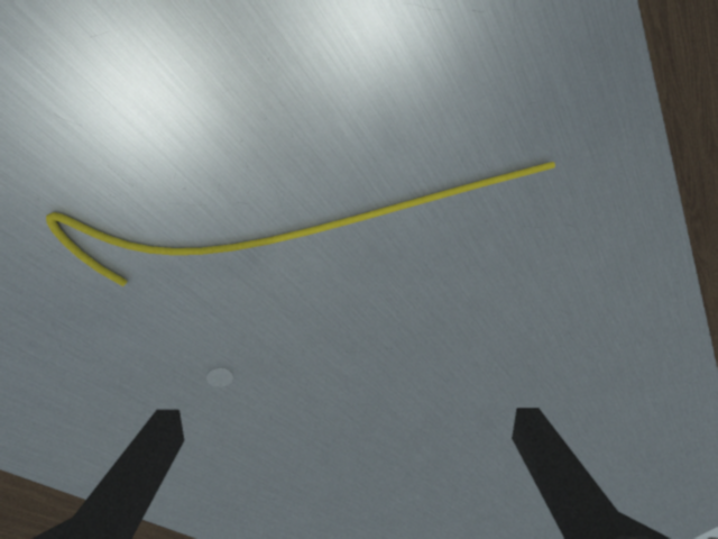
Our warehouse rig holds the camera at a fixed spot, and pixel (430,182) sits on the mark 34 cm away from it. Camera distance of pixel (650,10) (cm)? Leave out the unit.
118
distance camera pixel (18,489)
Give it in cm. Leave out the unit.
167
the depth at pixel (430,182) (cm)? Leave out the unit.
34
